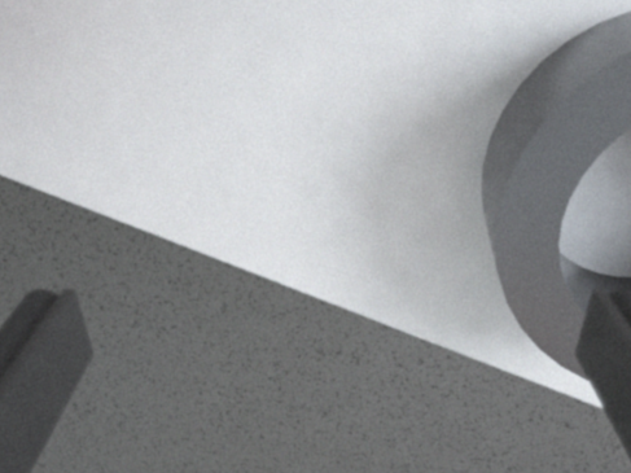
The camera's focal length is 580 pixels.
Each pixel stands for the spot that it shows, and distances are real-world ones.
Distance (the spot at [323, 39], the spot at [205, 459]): 57.5 in
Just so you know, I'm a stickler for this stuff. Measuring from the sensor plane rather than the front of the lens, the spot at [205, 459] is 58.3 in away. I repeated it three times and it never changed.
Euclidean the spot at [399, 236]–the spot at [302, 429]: 49.5 in
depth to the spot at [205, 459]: 58.3 in
